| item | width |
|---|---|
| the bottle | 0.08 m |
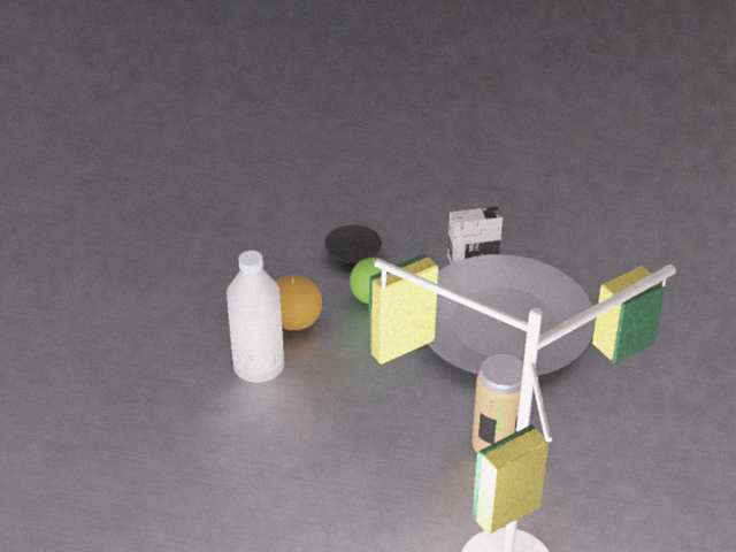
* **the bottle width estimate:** 0.08 m.
